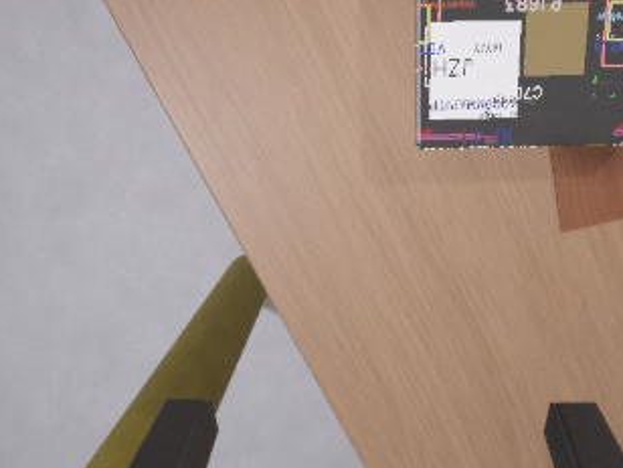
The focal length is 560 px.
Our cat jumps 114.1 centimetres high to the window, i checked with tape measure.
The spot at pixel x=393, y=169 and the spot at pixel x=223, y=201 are 12.1 centimetres apart.
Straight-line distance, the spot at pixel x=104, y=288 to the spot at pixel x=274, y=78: 89.5 centimetres.
